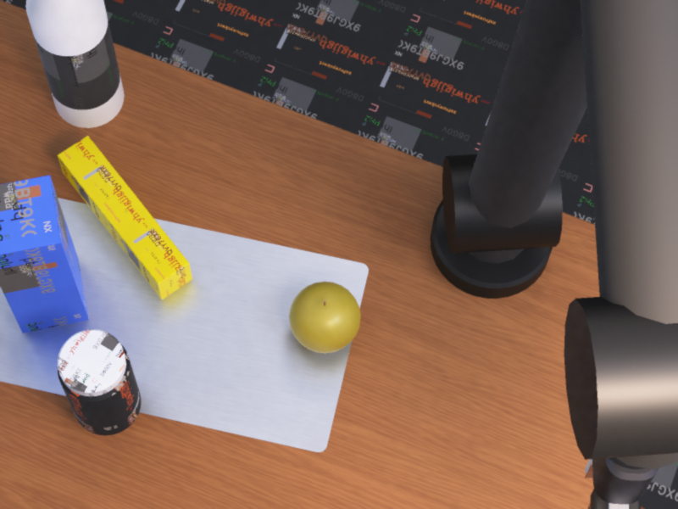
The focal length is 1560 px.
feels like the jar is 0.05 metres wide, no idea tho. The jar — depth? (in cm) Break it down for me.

Physical span ≈ 6.5 cm
Edges: (65, 393), (132, 371)
Span in the image = √((132 - 65)² + (393 - 371)²) = 71 px
Depth = focal length × physical span / span in the image = 1560 × 6.5 / 71 = 142.8 cm
